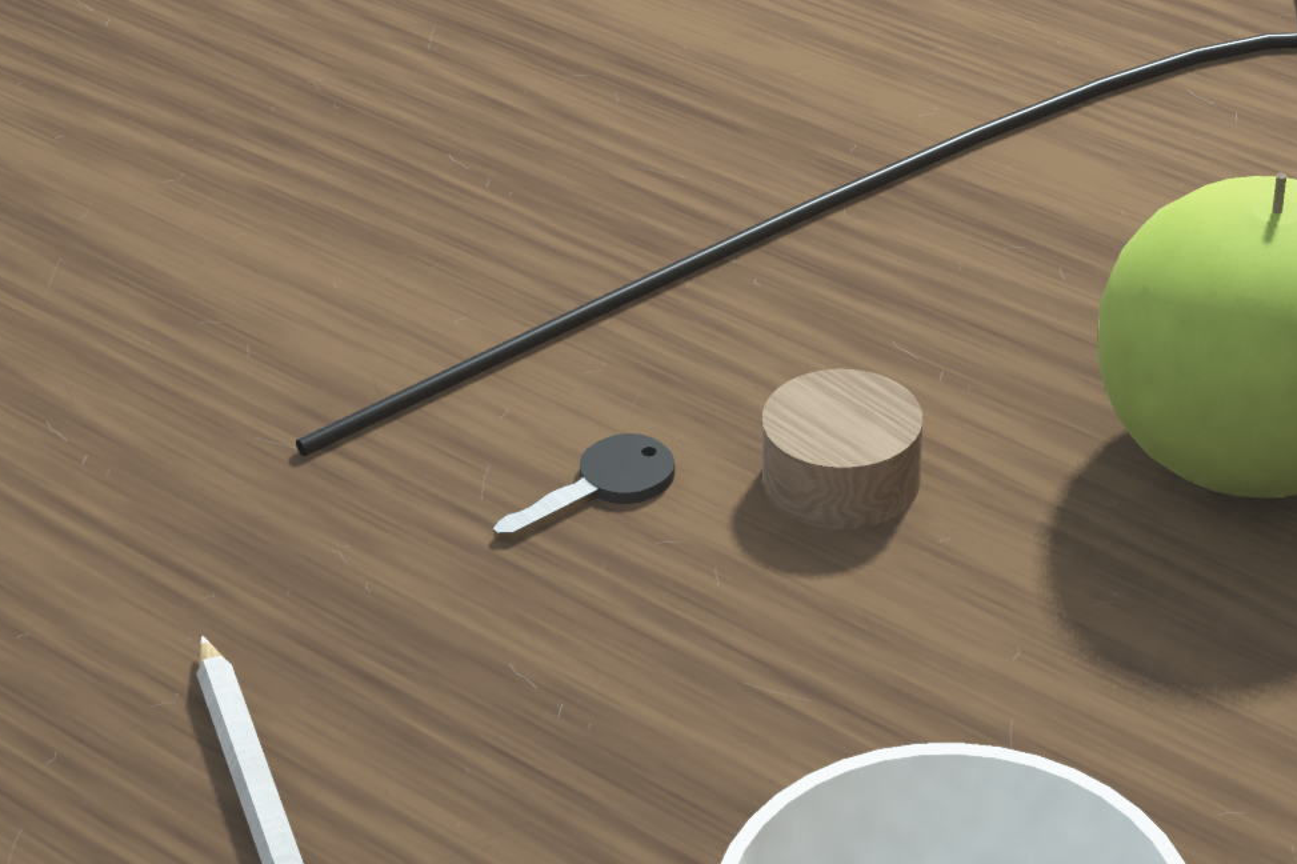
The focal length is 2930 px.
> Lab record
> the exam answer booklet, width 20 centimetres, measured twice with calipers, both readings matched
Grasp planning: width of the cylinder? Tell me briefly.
The cylinder measures 4 centimetres across.
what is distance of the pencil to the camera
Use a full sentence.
In camera coordinates, the pencil has a depth of 65.7 centimetres.
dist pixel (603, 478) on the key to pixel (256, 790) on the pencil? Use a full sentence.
Taking depth into account, pixel (603, 478) on the key and pixel (256, 790) on the pencil are 13.6 centimetres apart.
